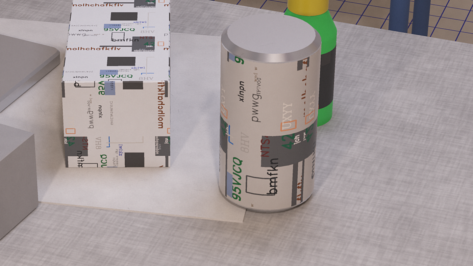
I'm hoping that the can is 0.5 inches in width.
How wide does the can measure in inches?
The can: about 2.6 inches.
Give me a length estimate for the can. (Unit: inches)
Around 5.3 inches long.
